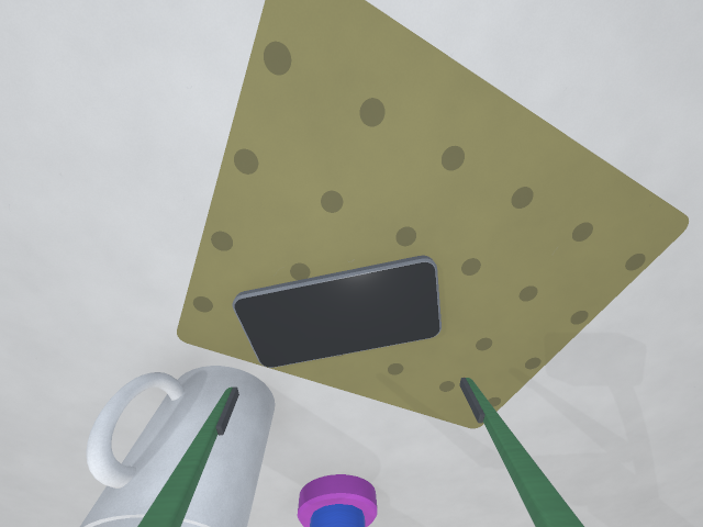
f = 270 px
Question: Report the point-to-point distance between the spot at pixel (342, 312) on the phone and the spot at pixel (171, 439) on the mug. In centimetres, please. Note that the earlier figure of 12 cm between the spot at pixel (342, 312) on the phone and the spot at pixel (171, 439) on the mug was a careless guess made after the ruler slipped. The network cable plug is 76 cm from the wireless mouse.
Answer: Roughly 13.2 cm.

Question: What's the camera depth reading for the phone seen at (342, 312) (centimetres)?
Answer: Roughly 19.4 cm.

